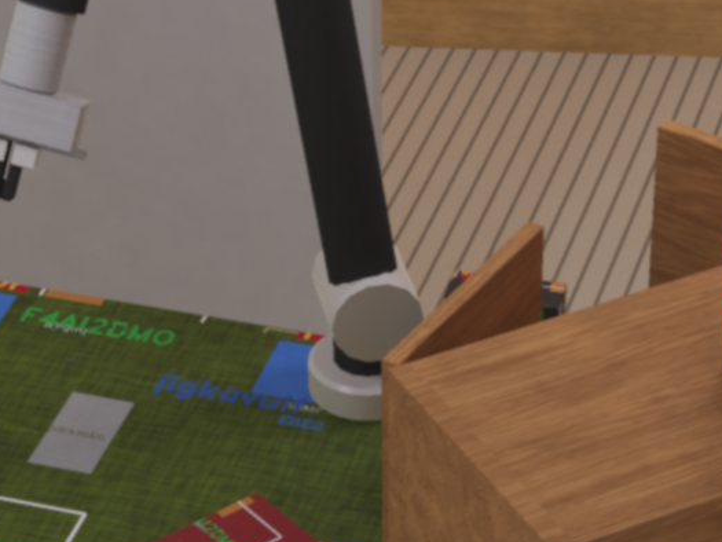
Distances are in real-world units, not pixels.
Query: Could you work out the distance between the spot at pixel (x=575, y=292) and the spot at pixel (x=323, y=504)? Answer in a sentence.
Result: A string stretched from the spot at pixel (x=575, y=292) to the spot at pixel (x=323, y=504) would measure 6ft.
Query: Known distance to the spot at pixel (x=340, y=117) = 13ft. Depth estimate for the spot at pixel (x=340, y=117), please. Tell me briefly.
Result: The spot at pixel (x=340, y=117) is at a depth of 13ft.
